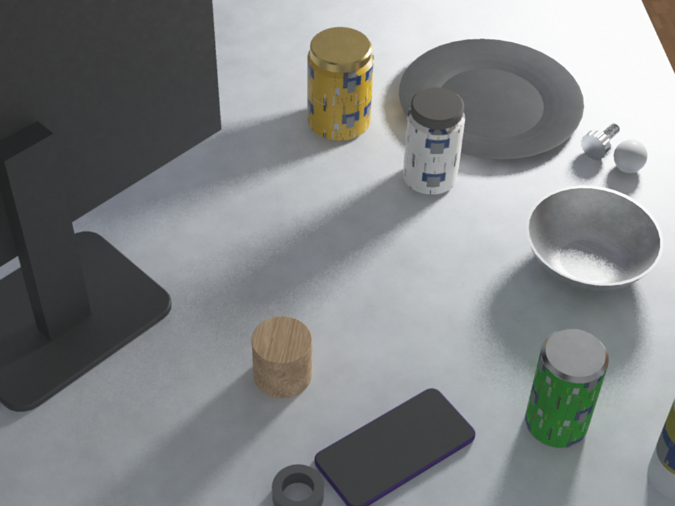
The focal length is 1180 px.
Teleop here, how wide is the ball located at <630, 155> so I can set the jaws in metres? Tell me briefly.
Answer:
Close to 0.042 m.
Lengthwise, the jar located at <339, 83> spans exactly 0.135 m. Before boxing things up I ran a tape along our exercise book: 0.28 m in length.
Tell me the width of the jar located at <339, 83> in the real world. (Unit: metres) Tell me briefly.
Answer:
0.076 m
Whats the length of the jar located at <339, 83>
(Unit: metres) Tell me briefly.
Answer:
The stated value is 0.135 m.
